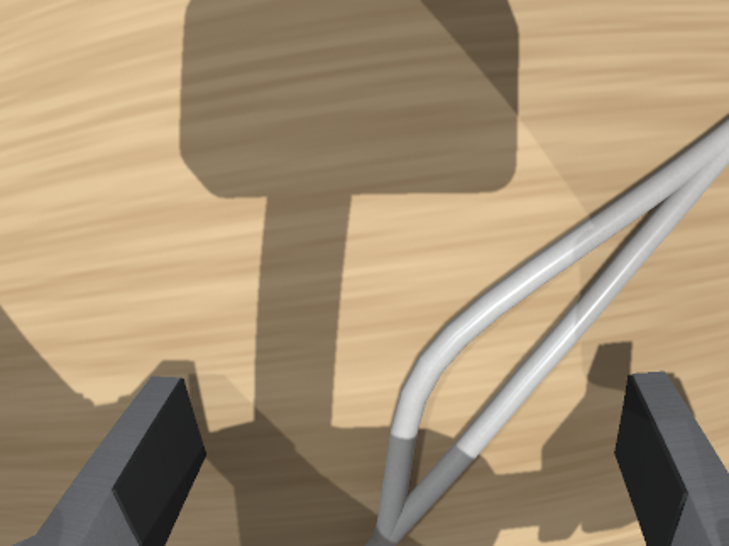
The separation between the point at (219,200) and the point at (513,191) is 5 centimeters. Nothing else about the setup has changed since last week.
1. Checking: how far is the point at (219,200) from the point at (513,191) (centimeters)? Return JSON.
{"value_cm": 5}
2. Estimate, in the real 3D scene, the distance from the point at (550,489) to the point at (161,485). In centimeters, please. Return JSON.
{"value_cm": 7.3}
